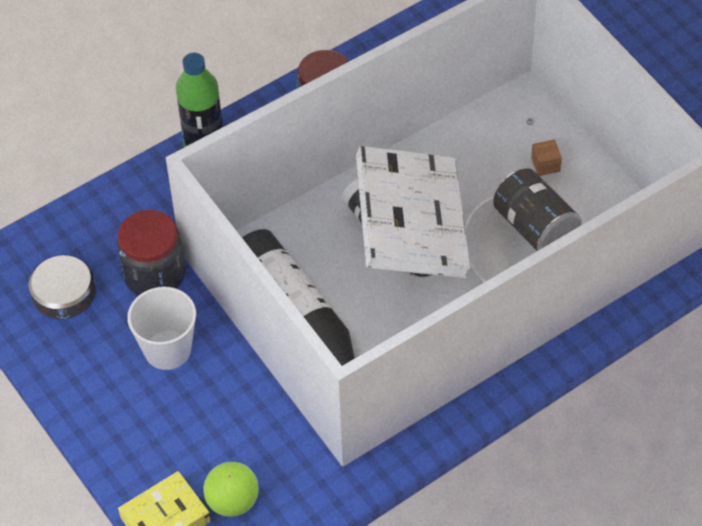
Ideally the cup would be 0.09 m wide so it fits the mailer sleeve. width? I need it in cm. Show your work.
Distance from the camera ≈ 269.4 cm
Edge pixels: (137, 341), (195, 312)
Span in the image = √((195 − 137)² + (341 − 312)²) = 65 px
Focal length ≈ 2060 px
True span = distance from the camera × span in the image / focal length = 269.4 × 65 / 2060 = 8.5 cm
